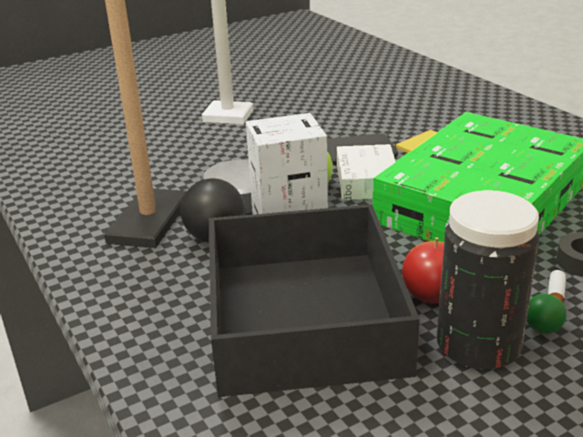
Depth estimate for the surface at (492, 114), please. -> 108.1 centimetres
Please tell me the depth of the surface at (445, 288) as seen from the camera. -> 59.9 centimetres
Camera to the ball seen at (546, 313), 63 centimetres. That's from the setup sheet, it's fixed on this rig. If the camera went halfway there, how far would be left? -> 31.5 centimetres
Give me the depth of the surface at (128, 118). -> 77.2 centimetres
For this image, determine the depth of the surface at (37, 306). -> 159.8 centimetres
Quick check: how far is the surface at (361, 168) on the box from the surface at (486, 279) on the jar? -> 33.9 centimetres
